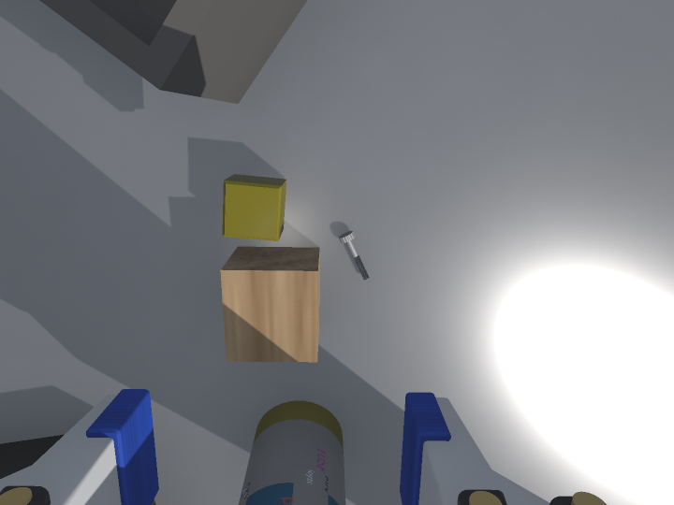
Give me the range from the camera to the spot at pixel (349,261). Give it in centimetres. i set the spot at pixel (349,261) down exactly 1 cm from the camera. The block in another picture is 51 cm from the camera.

1 cm can't be right. It looks like about 20.6 cm.

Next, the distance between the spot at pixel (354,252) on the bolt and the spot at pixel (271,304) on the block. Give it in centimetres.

About 4.7 cm.

